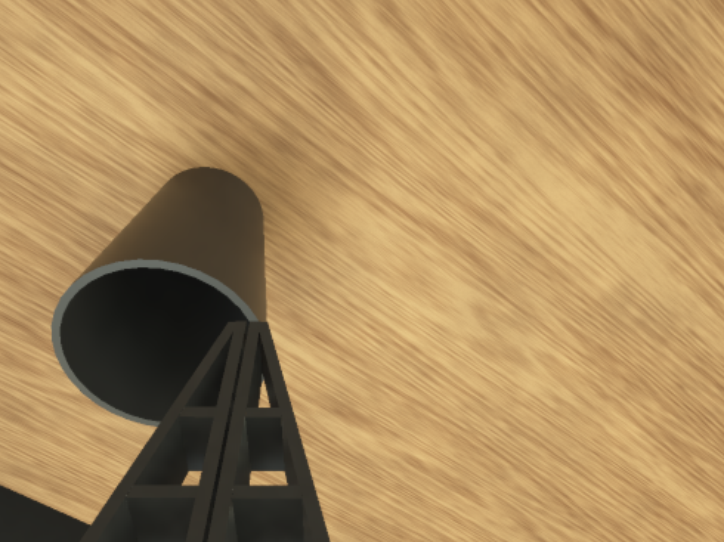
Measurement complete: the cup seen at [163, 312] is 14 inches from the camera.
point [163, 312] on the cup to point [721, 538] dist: 21.7 inches
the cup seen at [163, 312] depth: 14 inches
